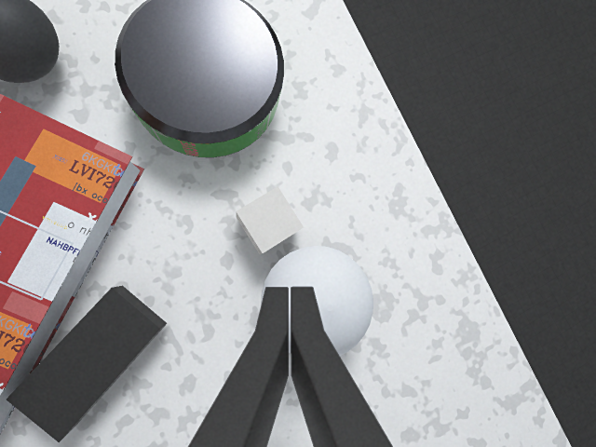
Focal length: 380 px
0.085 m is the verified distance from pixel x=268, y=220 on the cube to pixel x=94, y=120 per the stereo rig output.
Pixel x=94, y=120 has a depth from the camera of 0.16 m.
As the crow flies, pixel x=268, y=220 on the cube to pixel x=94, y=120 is 0.085 m.
